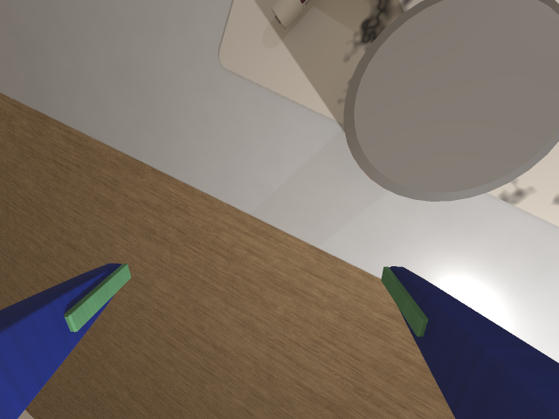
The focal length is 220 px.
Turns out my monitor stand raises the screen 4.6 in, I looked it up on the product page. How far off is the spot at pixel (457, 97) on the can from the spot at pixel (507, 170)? approx. 1.1 in
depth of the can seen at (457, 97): approx. 2.8 in
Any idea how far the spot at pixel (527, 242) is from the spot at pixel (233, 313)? approx. 49.1 in
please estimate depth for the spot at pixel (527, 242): approx. 6.7 in
